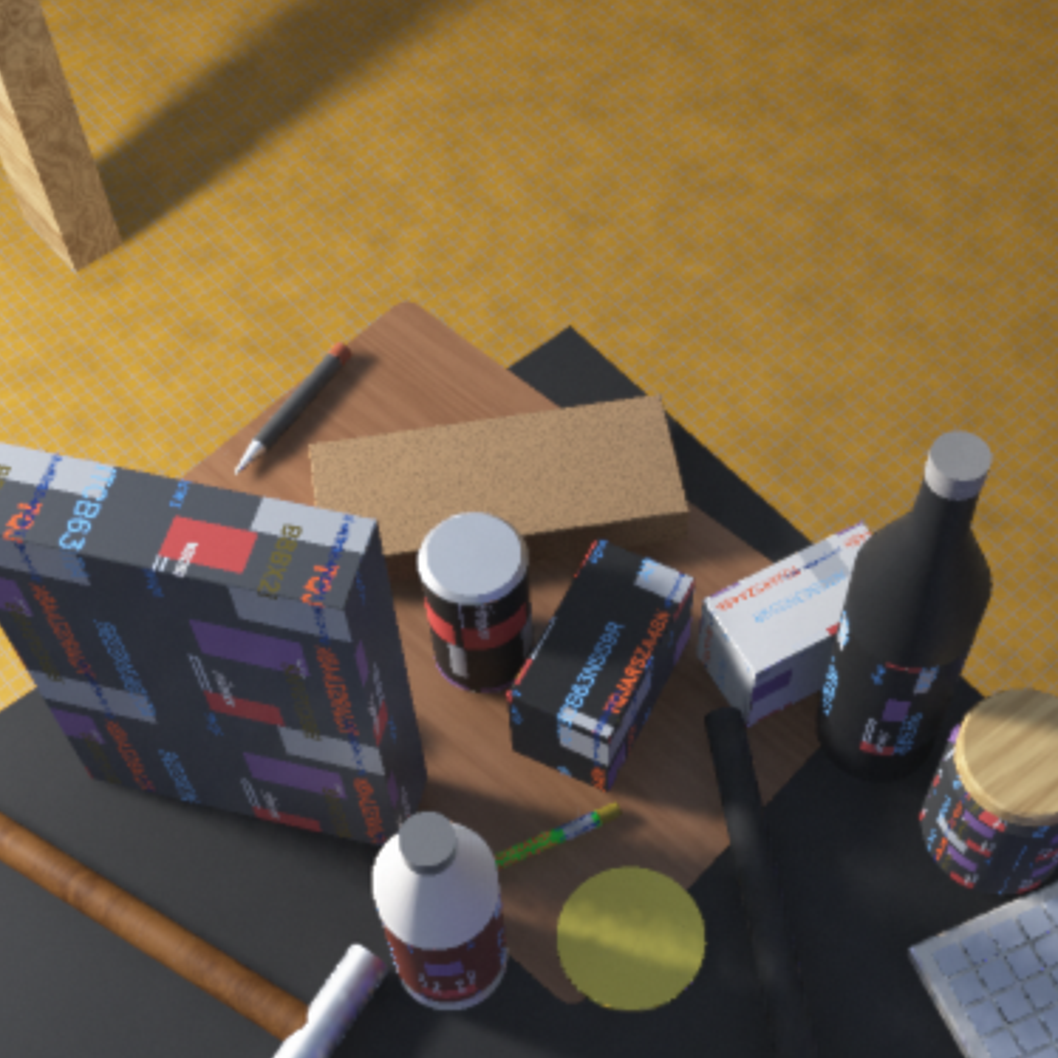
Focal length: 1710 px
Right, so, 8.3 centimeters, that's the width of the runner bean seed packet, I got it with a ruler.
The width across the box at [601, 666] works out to 8.1 centimeters.
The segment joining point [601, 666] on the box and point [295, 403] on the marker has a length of 33.8 centimeters.
